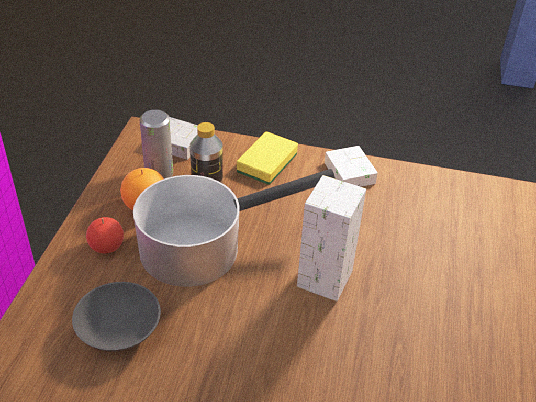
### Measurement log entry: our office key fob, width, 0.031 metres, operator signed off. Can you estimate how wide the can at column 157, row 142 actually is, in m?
0.051 meters

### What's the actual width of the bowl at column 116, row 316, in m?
0.129 meters

